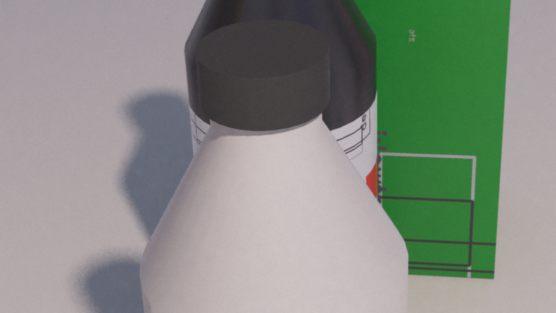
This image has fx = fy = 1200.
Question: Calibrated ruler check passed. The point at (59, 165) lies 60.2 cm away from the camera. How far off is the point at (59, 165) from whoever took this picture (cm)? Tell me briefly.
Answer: 60.2 cm, as you mentioned.

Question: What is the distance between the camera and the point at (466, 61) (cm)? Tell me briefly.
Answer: It's 45.5 cm away.

